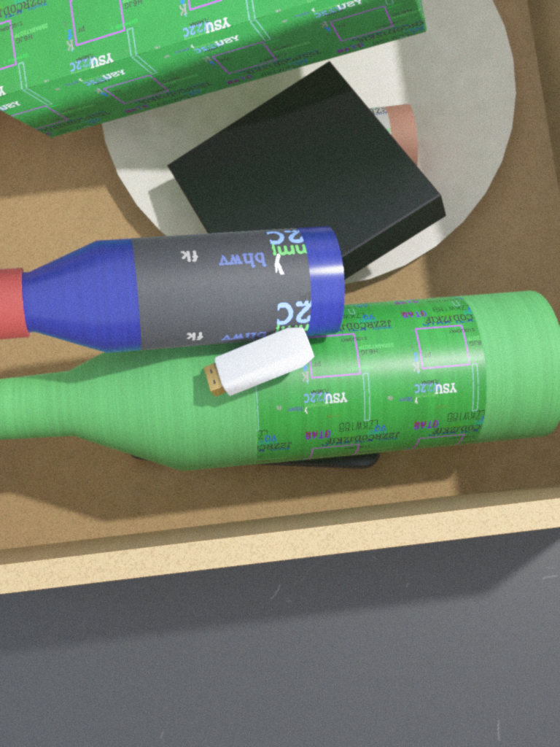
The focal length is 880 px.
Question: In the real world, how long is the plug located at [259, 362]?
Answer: Roughly 4.7 cm at its longest.

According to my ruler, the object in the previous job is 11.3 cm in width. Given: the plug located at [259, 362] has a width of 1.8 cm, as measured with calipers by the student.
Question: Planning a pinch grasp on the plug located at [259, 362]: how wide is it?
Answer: From what you told me, 1.8 cm.

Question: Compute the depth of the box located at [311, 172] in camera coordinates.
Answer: 47.4 cm from the camera.

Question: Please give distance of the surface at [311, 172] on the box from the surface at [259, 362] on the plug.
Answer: I get 14.2 cm.

